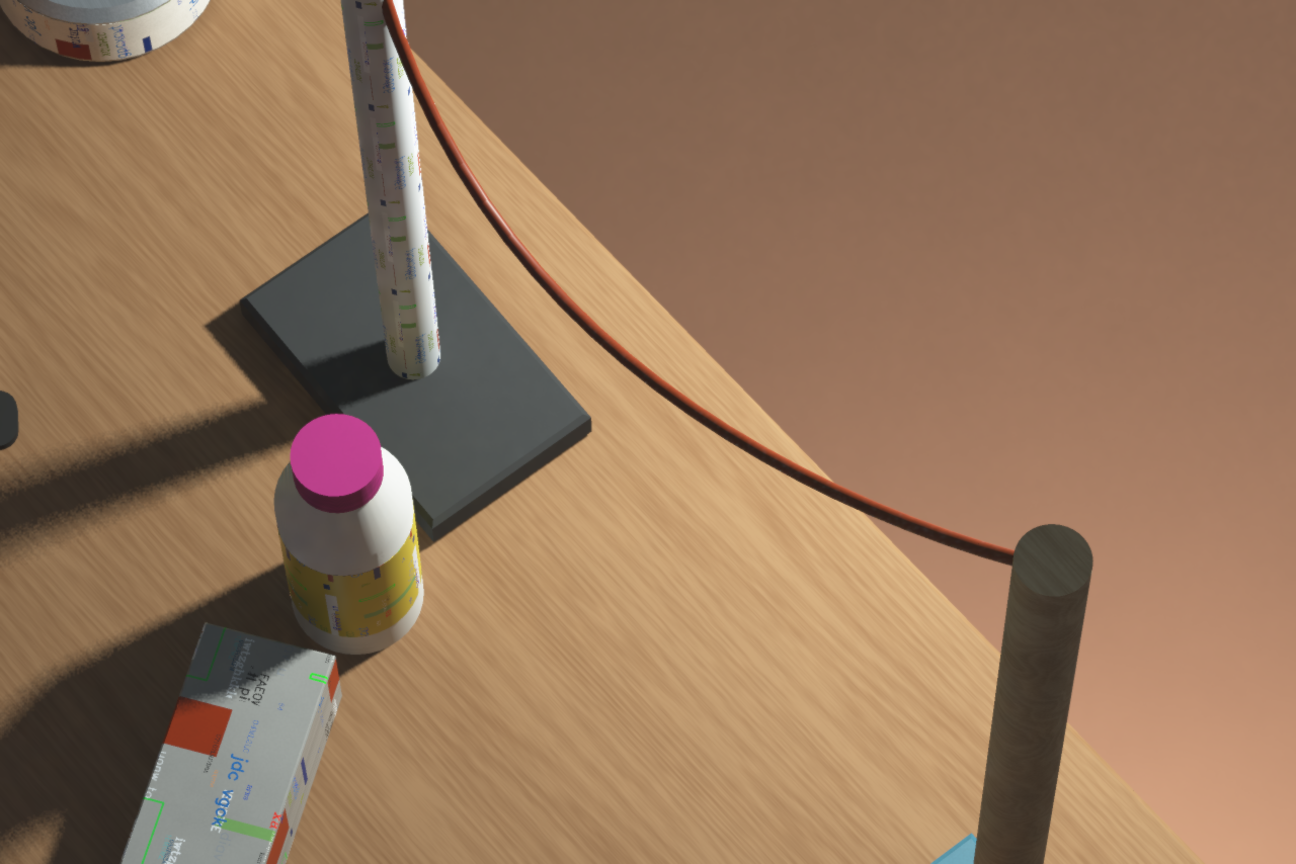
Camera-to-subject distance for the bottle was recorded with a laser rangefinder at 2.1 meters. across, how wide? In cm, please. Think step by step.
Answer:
Distance ≈ 210.0 cm (from the question)
Opposite edges: (280, 544), (415, 523)
Size in pixels = √((415 − 280)² + (544 − 523)²) = 137 px
Focal length ≈ 4960 px
Actual size = distance × size in pixels ÷ focal length = 210.0 × 137 ÷ 4960 = 5.8 cm
